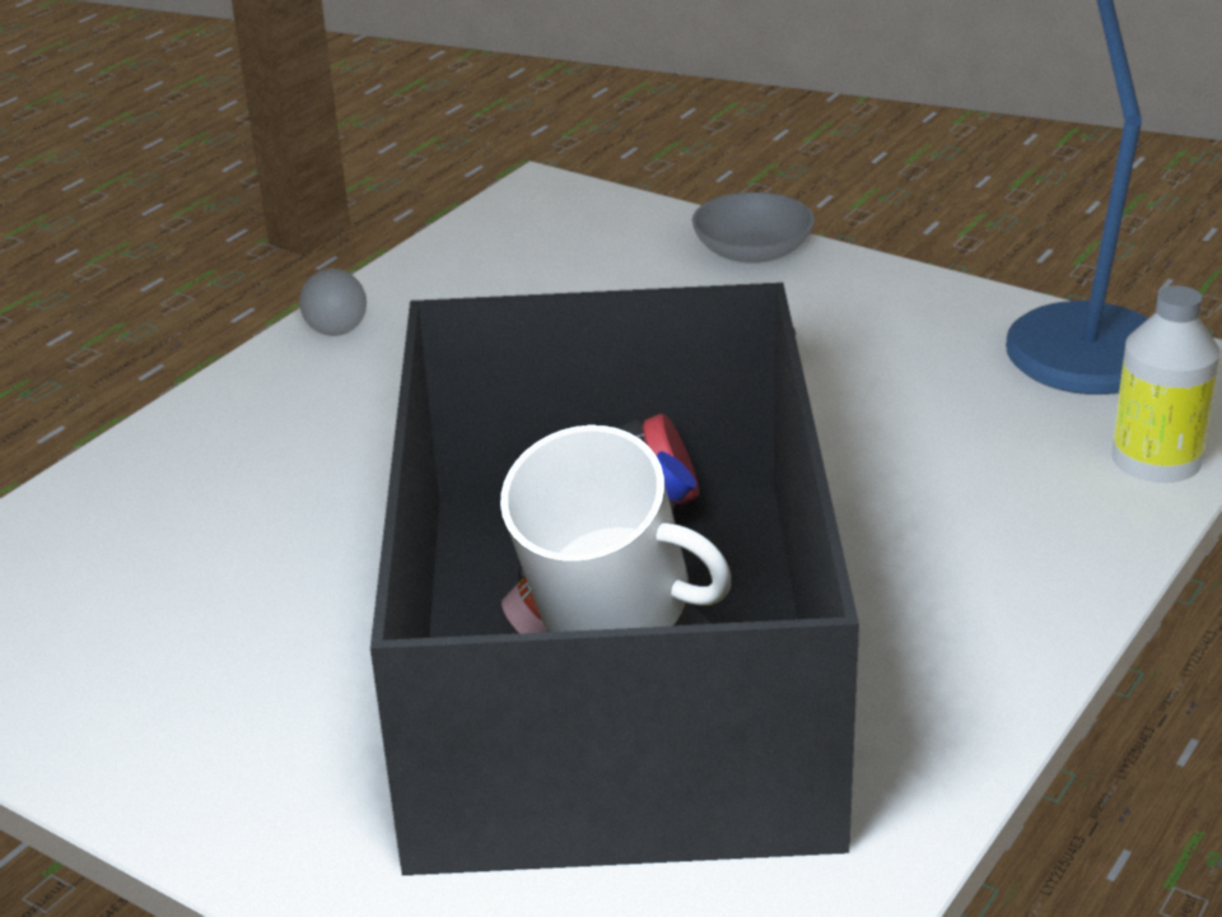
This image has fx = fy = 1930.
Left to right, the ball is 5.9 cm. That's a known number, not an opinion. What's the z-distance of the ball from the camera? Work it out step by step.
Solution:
Real size ≈ 5.9 cm, as given
Endpoints: (309, 278), (356, 325)
Size in the image = √((356 - 309)² + (325 - 278)²) = 66 px
Distance from the camera = focal length × real size / size in the image = 1930 × 5.9 / 66 = 172.5 cm
